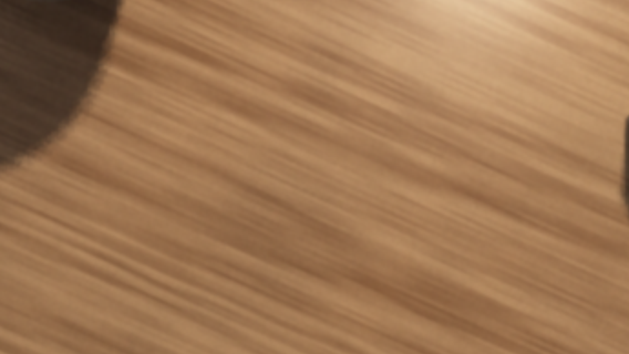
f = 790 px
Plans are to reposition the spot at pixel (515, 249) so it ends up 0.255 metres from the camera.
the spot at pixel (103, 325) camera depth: 0.245 metres.
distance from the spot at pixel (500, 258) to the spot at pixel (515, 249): 0.005 metres.
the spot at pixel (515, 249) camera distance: 0.231 metres.
